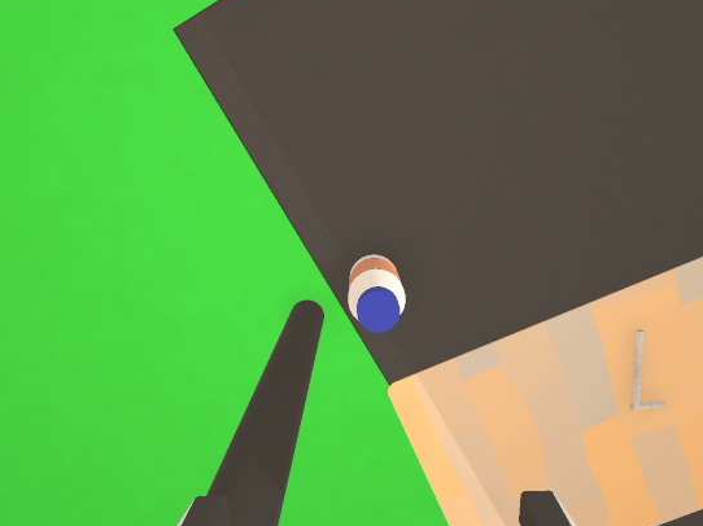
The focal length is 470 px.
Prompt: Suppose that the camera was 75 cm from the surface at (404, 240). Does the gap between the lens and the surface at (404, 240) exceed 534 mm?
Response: yes

